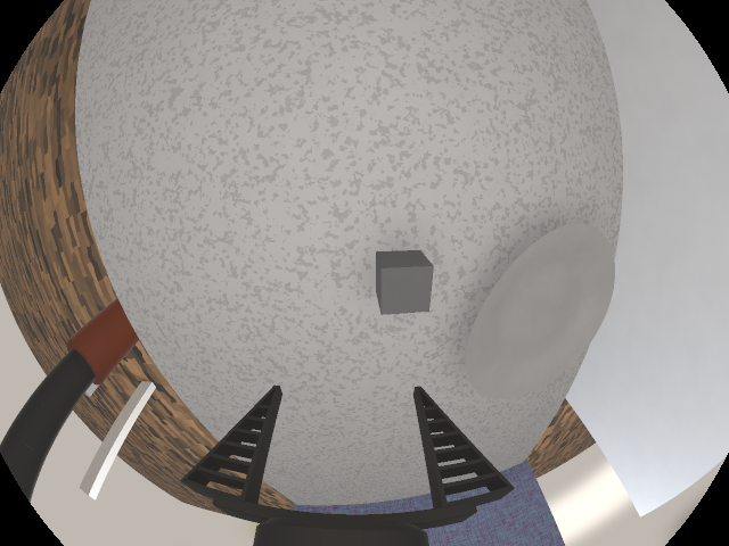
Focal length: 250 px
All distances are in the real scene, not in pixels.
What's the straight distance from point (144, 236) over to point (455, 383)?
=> ~332 millimetres.
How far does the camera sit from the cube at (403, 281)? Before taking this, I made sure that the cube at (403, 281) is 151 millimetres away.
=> 151 millimetres.
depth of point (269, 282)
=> ~181 millimetres.
